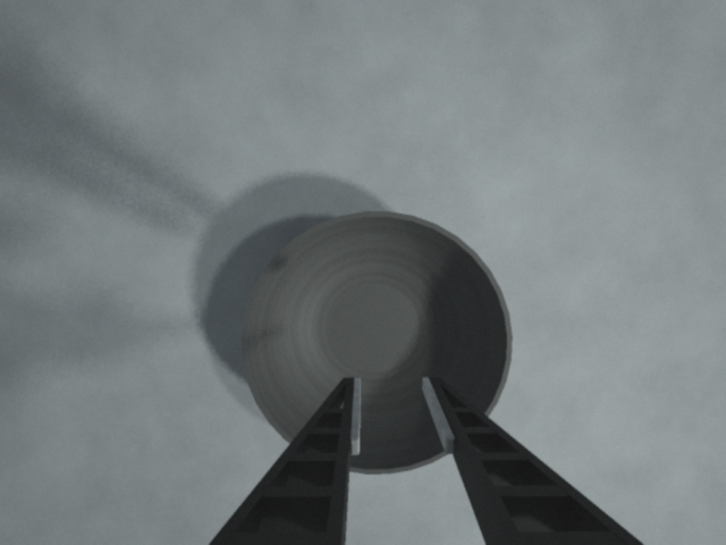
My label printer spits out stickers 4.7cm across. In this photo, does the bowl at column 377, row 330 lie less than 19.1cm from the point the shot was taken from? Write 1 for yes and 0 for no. 0
